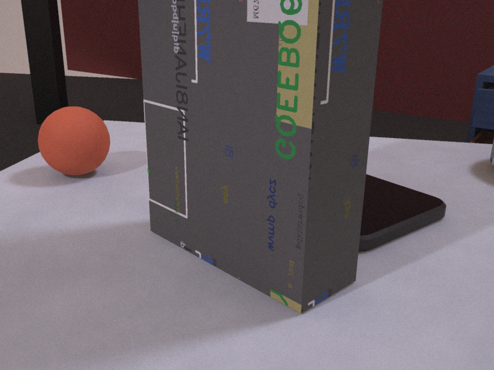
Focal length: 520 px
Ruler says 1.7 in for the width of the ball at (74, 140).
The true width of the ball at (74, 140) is 1.7 in.
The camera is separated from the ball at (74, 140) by 12.6 in.
